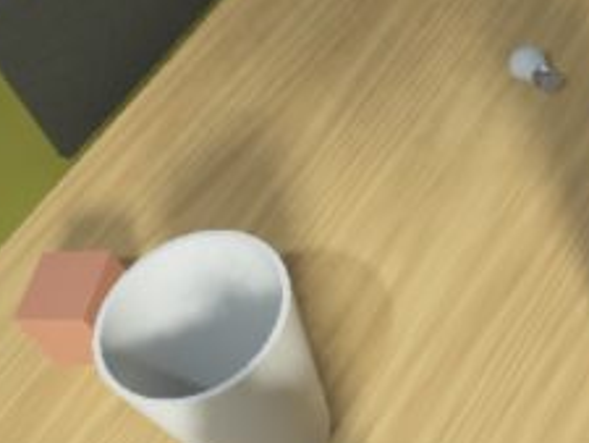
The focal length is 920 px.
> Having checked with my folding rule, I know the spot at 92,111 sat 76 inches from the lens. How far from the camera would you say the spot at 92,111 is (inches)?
76 inches
